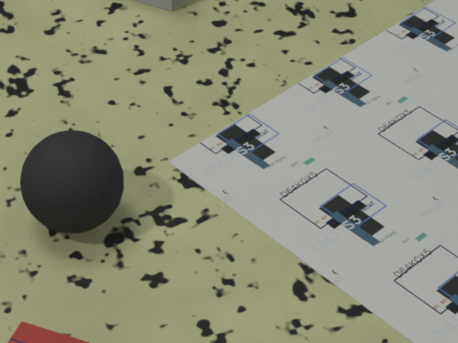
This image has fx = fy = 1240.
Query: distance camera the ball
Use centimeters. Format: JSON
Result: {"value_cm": 49}
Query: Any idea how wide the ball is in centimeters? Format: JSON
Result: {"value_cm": 4.1}
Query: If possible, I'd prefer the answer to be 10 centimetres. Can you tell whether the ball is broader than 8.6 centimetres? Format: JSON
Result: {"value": false}
